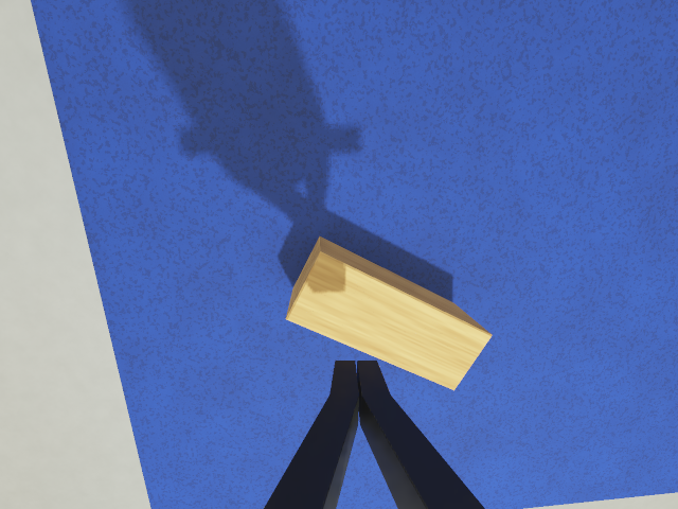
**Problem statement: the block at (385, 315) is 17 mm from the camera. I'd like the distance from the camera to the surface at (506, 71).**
19 cm

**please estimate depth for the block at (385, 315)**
It looks closer to 17 cm, so I'd double-check that 17 mm.

